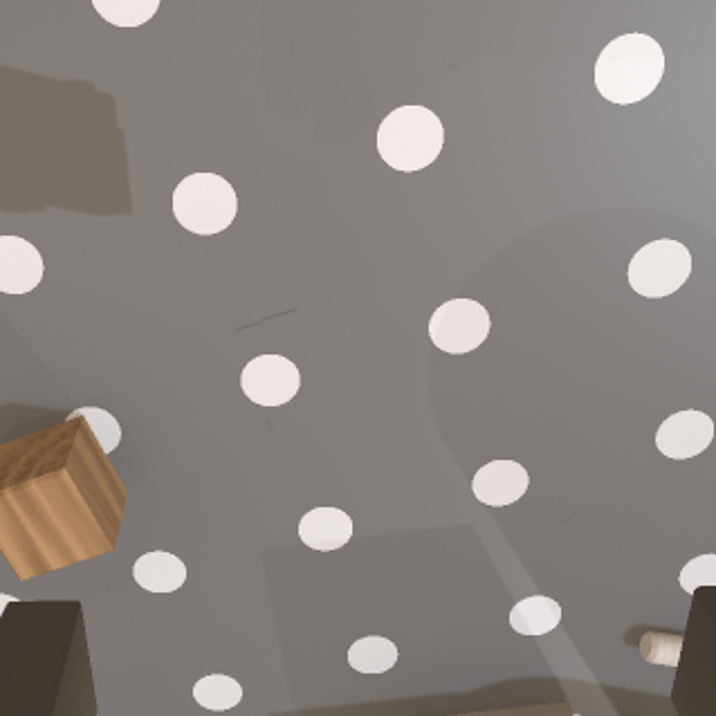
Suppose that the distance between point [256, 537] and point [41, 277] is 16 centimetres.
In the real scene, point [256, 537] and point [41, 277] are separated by 16 centimetres, point to point.
